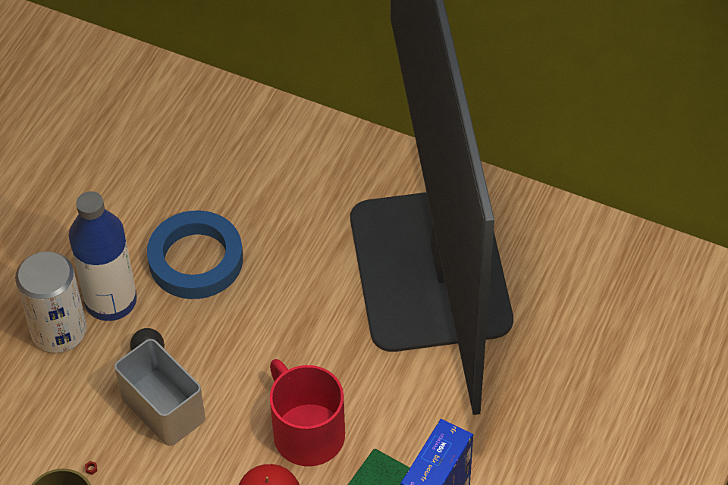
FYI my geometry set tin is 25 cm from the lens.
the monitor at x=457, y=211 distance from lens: 195 cm
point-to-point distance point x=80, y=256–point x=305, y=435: 33 cm
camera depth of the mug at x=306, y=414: 220 cm
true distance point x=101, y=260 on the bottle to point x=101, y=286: 5 cm
